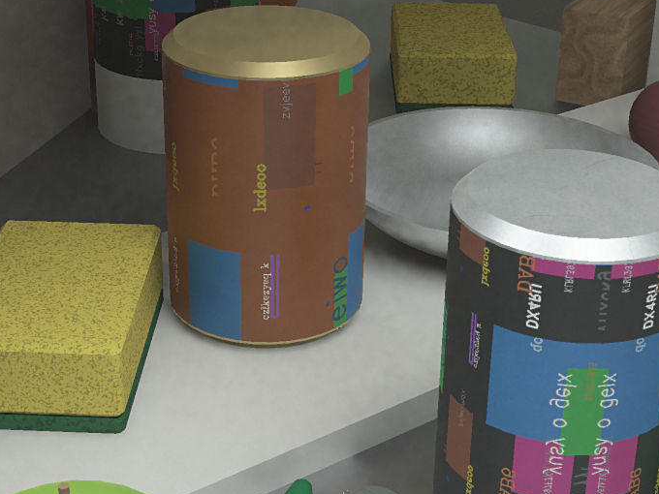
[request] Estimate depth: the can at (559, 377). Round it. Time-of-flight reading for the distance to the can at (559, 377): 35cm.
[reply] The stated value is 35cm.
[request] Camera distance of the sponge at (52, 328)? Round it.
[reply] The depth is 44cm.
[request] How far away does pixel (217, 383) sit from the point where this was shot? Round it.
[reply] Depth: 48cm.
